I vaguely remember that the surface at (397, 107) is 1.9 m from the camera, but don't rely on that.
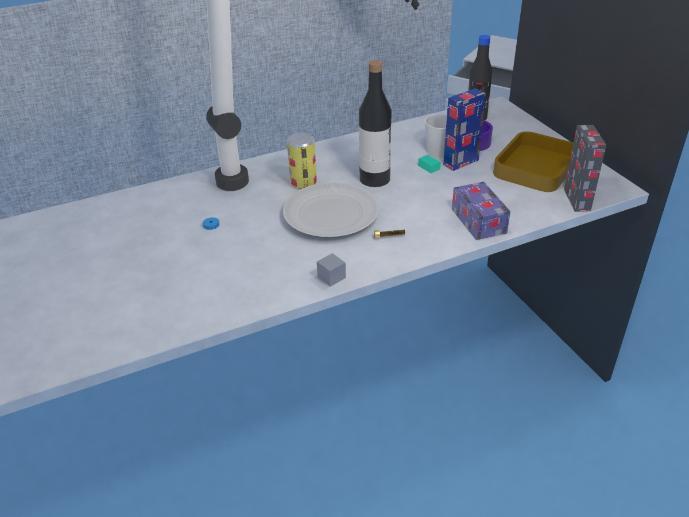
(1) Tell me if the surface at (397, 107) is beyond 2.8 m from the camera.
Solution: Nope.
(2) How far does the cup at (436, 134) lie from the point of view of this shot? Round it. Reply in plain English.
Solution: Close to 1.8 m.
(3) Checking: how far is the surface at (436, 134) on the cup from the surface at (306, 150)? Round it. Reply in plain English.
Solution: Close to 0.3 m.
